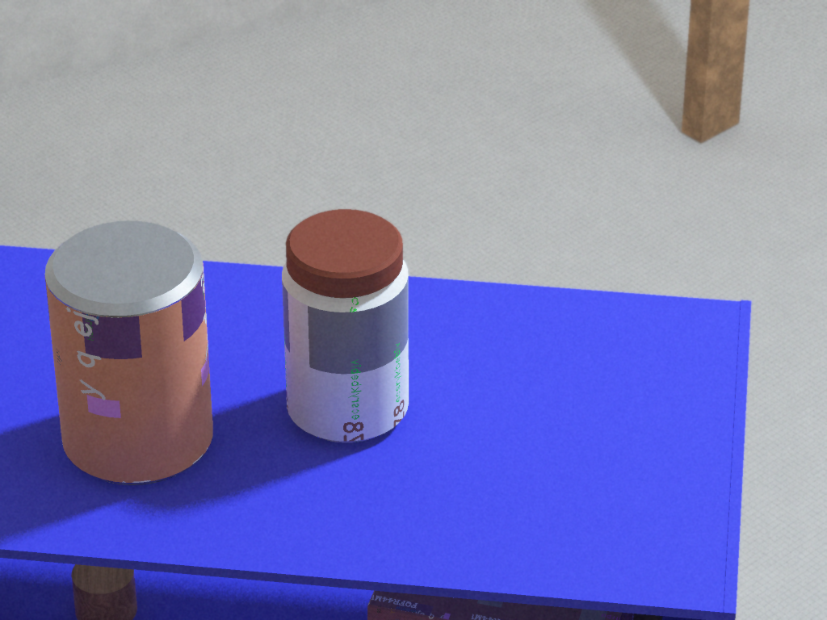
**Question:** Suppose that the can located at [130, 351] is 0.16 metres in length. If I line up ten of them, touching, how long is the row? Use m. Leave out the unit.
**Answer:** 1.6

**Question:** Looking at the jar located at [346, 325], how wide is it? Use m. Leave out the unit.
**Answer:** 0.08

